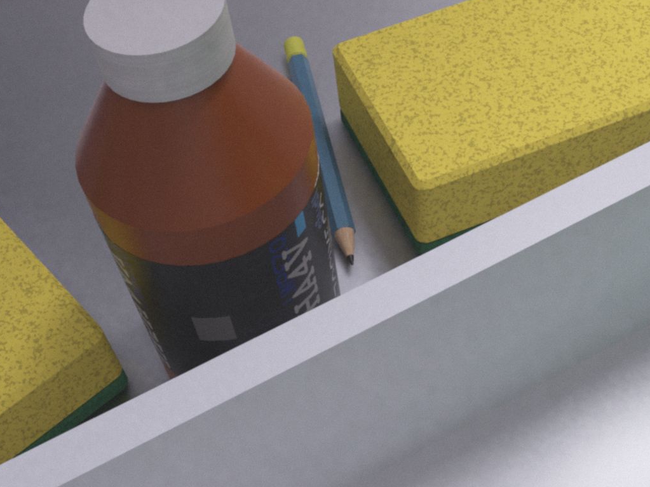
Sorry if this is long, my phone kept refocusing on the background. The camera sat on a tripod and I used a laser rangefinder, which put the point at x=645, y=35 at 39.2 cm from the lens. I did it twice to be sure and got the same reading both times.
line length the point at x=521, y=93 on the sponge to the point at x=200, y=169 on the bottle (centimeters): 16.9
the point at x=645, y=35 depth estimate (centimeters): 39.2
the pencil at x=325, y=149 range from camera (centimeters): 42
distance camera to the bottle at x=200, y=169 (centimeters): 26
